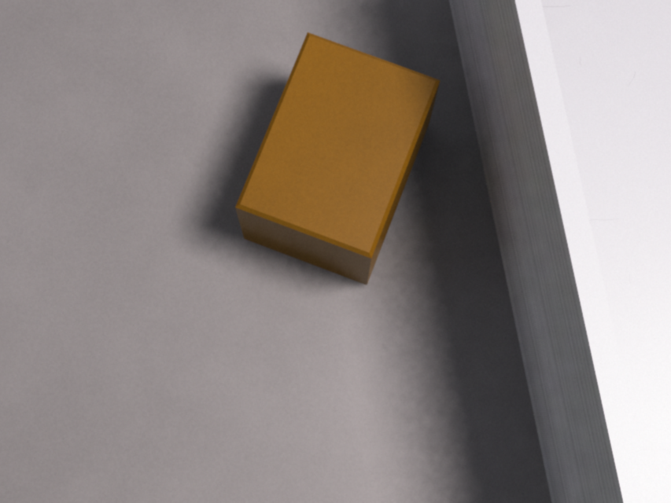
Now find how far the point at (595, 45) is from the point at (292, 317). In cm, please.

approximately 10.6 centimetres

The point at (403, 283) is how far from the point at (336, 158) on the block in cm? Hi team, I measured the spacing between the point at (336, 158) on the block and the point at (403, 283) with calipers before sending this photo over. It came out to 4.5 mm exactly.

4.5 mm can't be right. It looks like about 4.5 centimetres.

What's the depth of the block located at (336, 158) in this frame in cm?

approximately 29.1 centimetres

